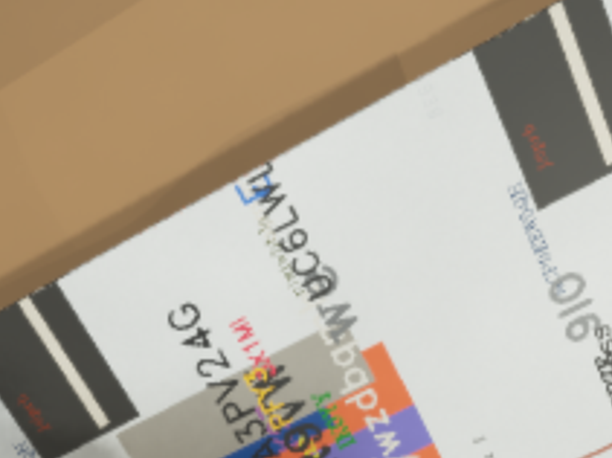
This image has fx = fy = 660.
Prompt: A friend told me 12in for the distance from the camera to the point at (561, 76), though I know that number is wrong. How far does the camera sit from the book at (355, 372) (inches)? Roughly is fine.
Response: 4in

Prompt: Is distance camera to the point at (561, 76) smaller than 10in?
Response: yes

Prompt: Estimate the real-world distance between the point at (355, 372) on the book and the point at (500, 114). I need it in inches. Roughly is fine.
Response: 2in

